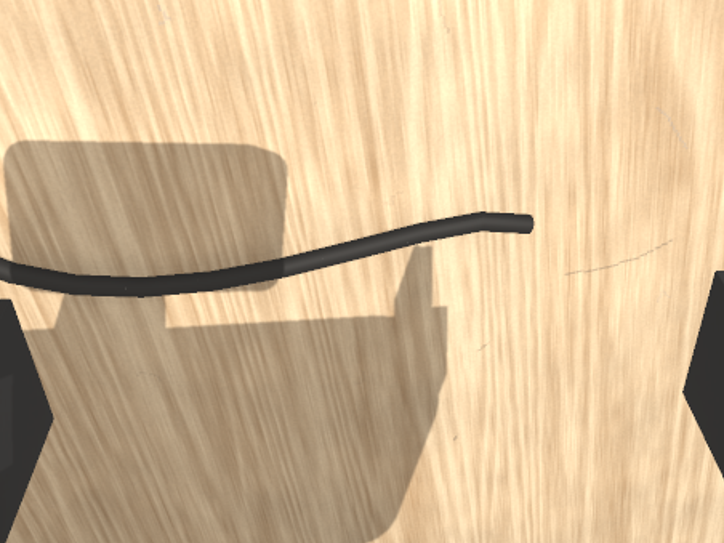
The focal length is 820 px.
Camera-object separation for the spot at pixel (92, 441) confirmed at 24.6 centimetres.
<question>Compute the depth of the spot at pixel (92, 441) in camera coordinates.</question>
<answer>24.6 centimetres.</answer>
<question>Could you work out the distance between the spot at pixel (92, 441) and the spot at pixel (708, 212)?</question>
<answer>Approximately 19.6 centimetres.</answer>
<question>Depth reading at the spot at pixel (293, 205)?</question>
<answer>Approximately 21.5 centimetres.</answer>
